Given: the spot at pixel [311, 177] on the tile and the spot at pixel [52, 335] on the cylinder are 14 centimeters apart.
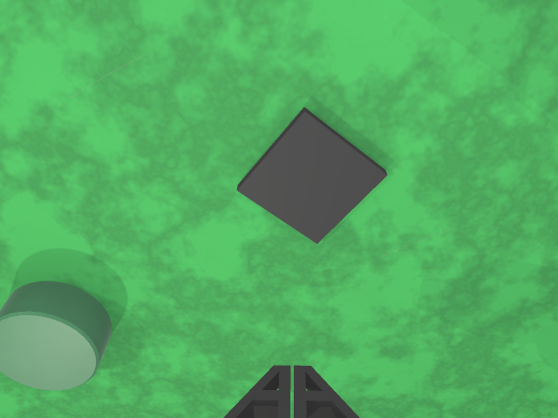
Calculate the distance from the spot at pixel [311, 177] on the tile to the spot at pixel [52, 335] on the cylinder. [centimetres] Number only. 14
